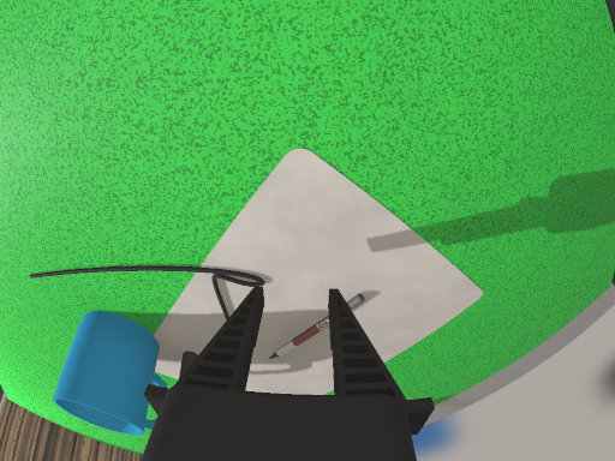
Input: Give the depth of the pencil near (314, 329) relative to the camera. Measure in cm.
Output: 24.7 centimeters
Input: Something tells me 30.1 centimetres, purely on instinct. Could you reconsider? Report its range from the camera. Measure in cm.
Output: 24.7 centimeters
